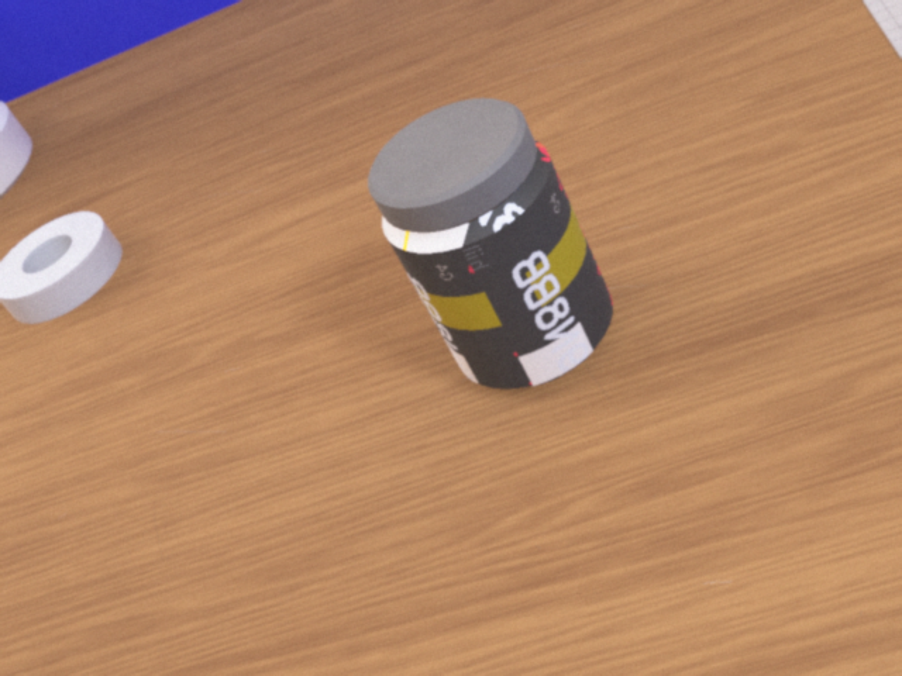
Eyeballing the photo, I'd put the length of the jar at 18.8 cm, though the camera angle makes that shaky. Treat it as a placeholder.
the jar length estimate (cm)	10.8
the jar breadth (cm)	6.3
